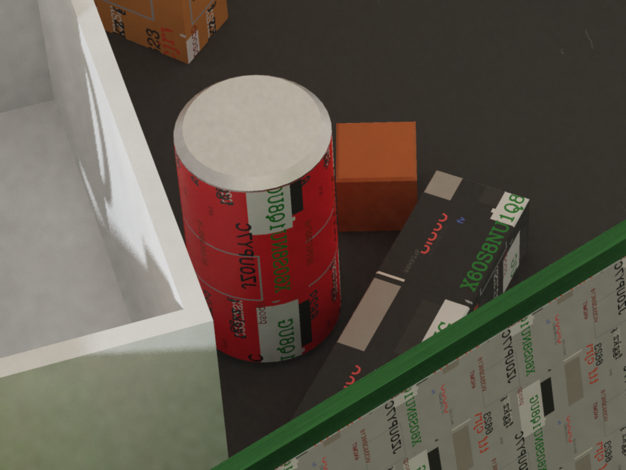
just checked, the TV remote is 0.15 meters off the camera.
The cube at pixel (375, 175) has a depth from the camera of 1.223 meters.
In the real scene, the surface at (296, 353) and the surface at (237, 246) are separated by 0.078 meters, point to point.
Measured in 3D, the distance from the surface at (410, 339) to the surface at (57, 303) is 0.169 meters.
